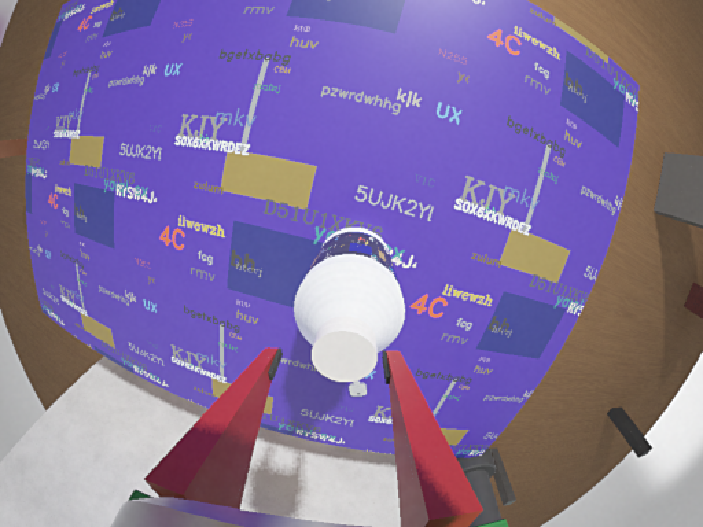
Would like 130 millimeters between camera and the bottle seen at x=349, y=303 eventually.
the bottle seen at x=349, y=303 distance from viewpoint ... 136 millimeters.
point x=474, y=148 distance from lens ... 211 millimeters.
